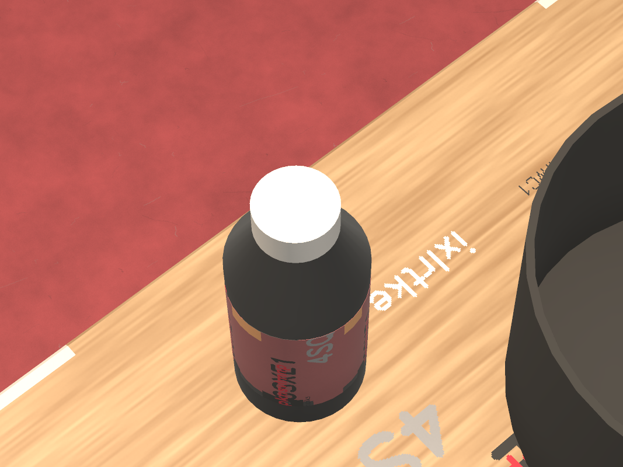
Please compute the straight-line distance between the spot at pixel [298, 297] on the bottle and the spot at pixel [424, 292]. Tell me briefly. Close to 11.6 centimetres.
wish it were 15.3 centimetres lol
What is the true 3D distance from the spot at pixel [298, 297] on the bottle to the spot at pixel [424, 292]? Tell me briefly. About 11.6 centimetres apart.
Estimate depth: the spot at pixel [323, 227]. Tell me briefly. Roughly 50.1 centimetres.
